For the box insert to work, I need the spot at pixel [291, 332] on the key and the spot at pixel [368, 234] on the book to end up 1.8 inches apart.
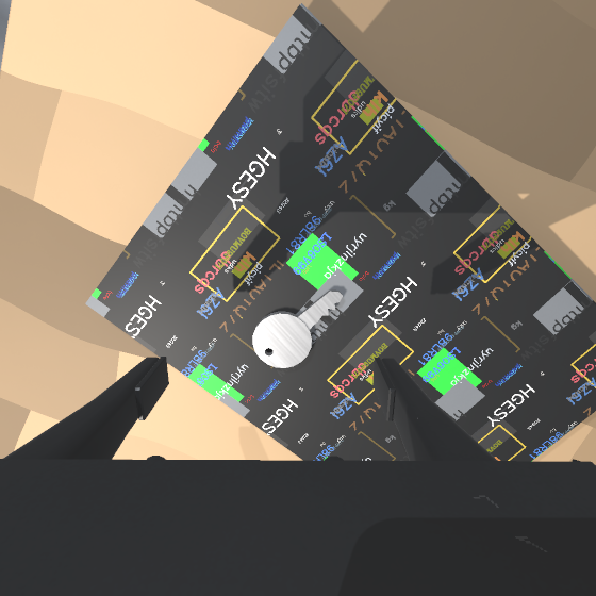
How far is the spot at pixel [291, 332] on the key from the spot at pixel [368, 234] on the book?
2.2 inches
